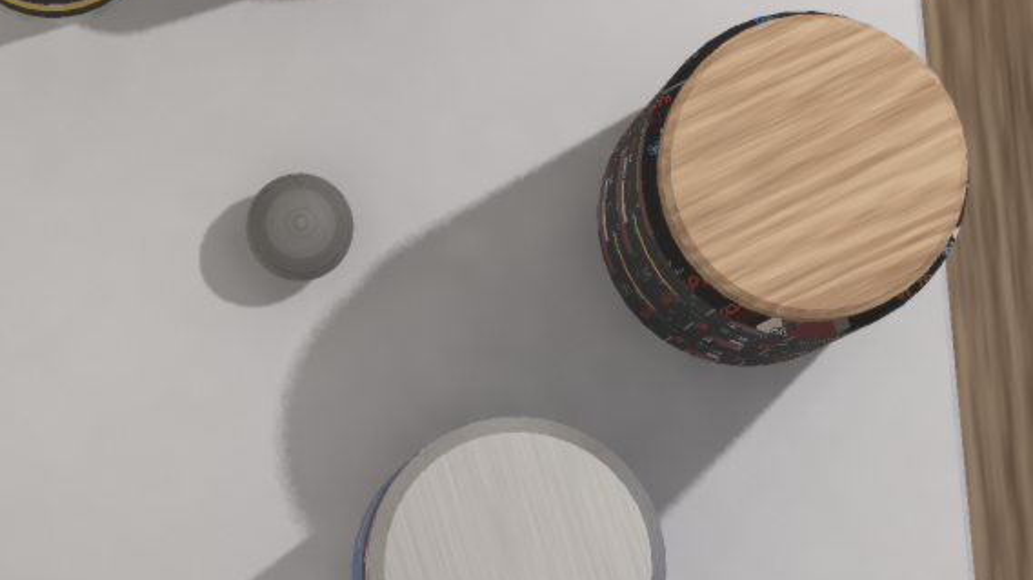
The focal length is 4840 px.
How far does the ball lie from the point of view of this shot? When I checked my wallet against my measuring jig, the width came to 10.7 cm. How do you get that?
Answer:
Physical span ≈ 2.8 cm
Opposite edges: (261, 264), (337, 189)
Span in the image = √((337 - 261)² + (264 - 189)²) = 107 px
Depth = focal length × physical span / span in the image = 4840 × 2.8 / 107 = 126.7 cm
